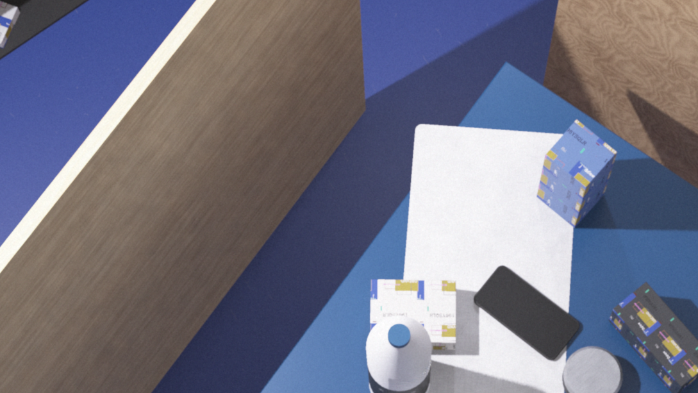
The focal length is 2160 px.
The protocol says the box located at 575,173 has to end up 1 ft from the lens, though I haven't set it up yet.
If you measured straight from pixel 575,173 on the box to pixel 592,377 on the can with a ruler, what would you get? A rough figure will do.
About 1 ft.
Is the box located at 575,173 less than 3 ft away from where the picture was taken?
No
